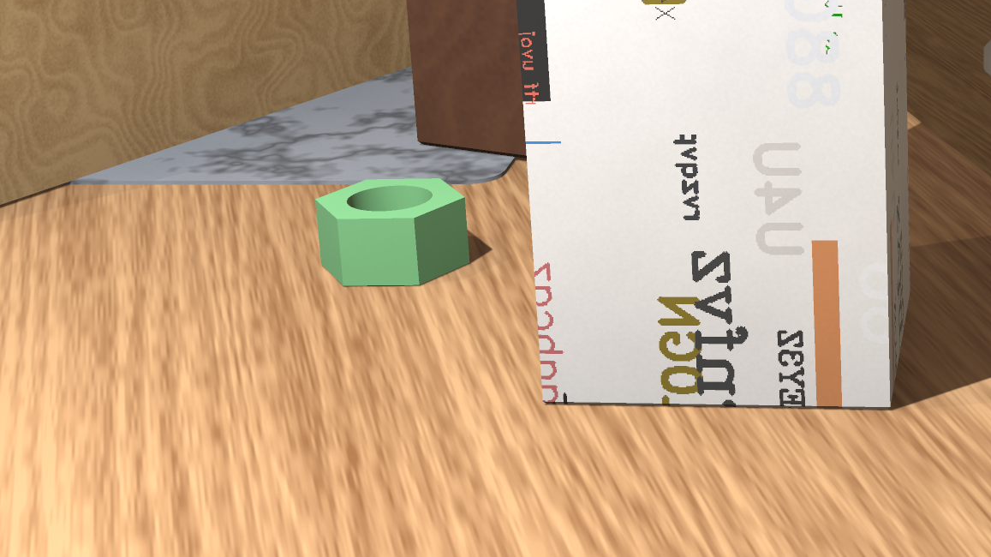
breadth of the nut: 3.6 centimetres
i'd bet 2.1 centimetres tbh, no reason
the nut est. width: 3.6 centimetres
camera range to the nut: 57.7 centimetres
